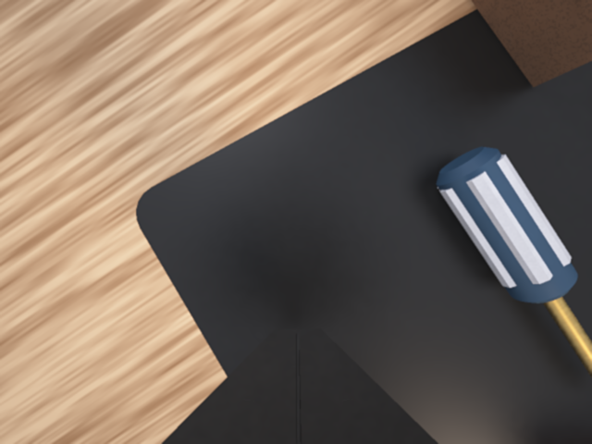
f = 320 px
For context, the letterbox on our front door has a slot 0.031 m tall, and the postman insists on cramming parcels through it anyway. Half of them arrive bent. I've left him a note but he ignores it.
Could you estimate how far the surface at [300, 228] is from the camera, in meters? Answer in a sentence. In camera coordinates, the surface at [300, 228] has a depth of 0.122 m.
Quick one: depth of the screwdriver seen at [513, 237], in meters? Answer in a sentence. The camera sees the screwdriver seen at [513, 237] at a depth of 0.101 m.
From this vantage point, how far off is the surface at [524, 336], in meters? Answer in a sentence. The distance between the lens and the surface at [524, 336] is 0.127 m.
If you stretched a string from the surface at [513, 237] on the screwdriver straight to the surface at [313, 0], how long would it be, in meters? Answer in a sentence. The surface at [513, 237] on the screwdriver and the surface at [313, 0] are 0.108 m apart.
